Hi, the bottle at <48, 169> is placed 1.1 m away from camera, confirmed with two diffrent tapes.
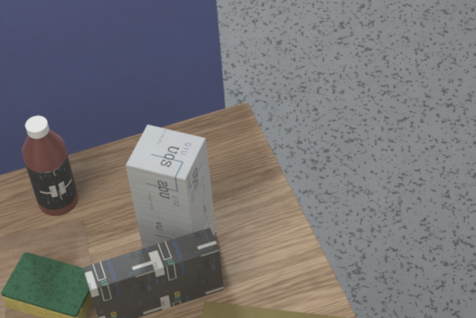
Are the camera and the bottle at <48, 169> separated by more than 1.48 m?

Nope

